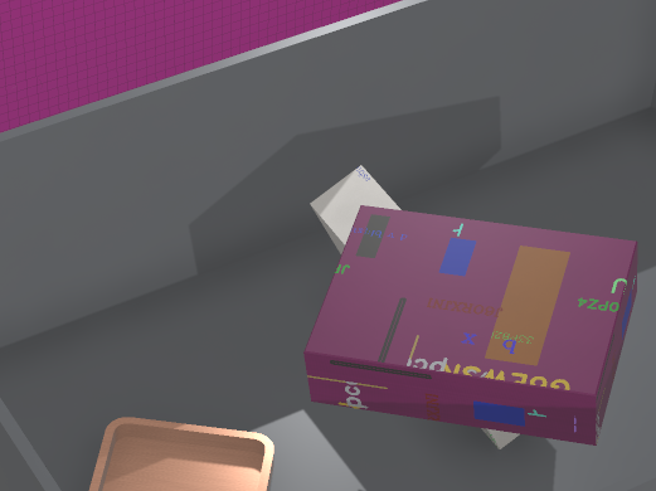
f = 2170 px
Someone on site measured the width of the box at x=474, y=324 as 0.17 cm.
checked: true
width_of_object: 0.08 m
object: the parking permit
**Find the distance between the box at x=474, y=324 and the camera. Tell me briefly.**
Somewhere near 1.21 m.

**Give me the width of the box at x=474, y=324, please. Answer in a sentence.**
That 0.17 cm doesn't fit this picture. I'd estimate 0.17 m.

